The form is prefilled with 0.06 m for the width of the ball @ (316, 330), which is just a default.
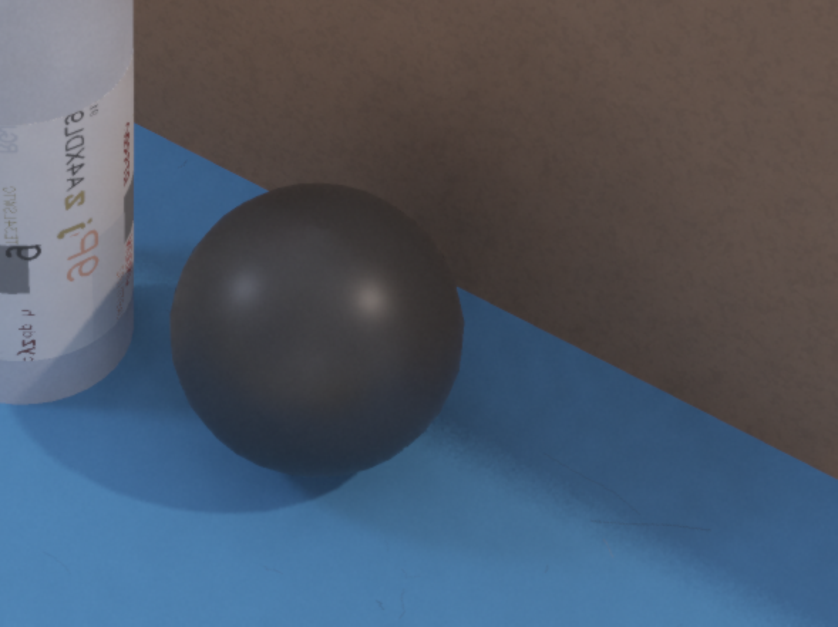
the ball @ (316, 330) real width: 0.07 m
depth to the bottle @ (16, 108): 0.59 m
